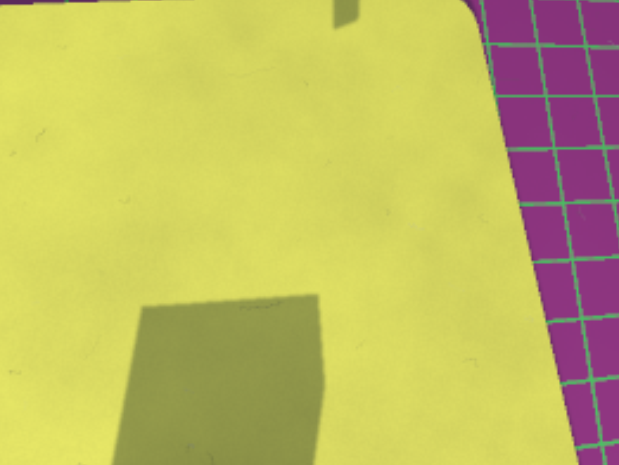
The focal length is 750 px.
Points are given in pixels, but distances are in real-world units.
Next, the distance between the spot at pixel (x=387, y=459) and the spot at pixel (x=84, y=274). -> It comes to 0.094 m.
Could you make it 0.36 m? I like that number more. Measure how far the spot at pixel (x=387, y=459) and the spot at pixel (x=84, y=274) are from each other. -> Close to 0.094 m.
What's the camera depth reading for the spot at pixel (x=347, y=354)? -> Roughly 0.211 m.
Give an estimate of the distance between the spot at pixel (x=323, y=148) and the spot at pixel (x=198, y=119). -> I'd say 0.037 m.
